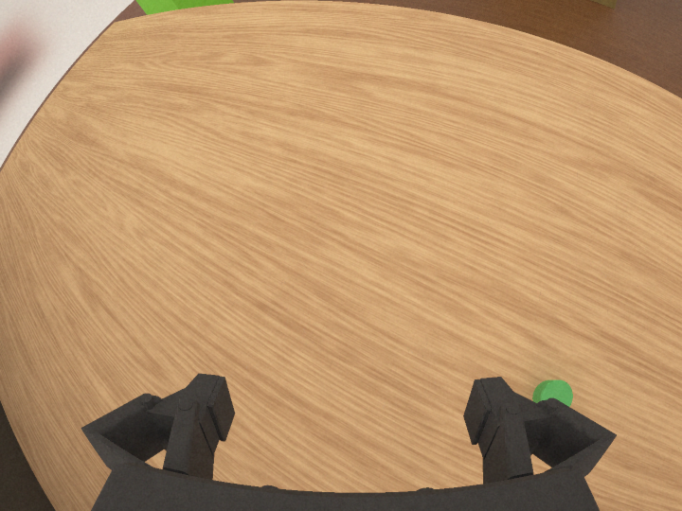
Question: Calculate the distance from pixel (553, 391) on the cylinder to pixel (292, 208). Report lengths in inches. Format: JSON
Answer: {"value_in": 13.7}

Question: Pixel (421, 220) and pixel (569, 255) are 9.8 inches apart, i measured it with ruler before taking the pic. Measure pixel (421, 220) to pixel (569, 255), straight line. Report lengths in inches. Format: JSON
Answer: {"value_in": 9.8}

